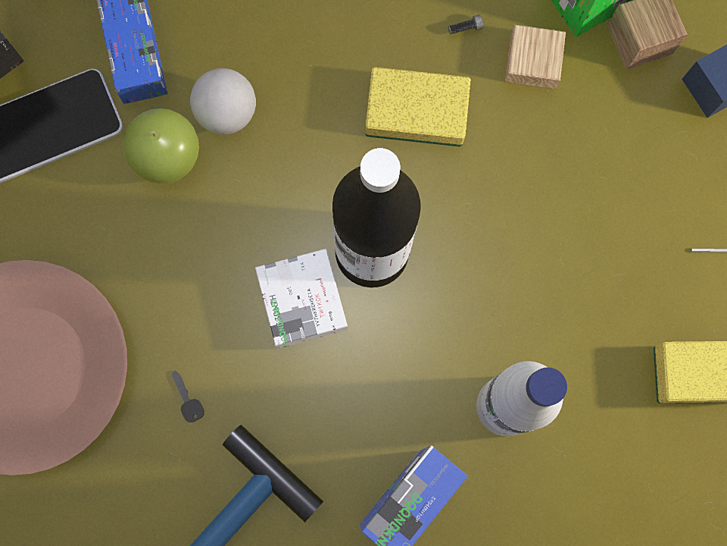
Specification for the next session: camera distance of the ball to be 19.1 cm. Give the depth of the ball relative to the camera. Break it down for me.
True span ≈ 6.5 cm
Opposite edges: (190, 101), (255, 101)
Apparent span = 255 − 190 = 65 px
Focal length ≈ 1070 px
Depth = focal length × true span ÷ apparent span = 1070 × 6.5 ÷ 65 = 107.0 cm
